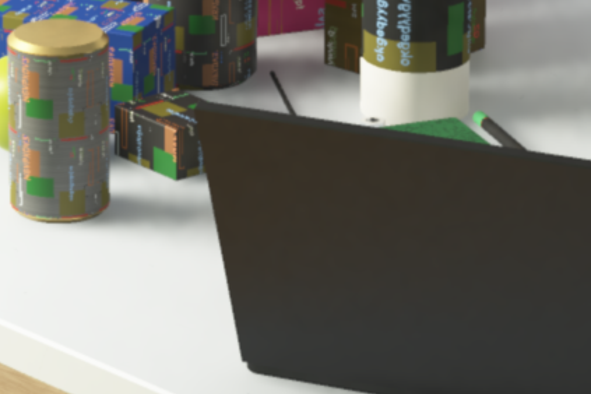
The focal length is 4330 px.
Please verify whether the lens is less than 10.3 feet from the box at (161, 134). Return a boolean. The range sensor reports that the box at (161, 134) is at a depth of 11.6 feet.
False.

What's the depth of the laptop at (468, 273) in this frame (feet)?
9.9 feet.

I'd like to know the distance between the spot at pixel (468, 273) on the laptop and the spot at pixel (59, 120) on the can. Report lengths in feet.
1.7 feet.

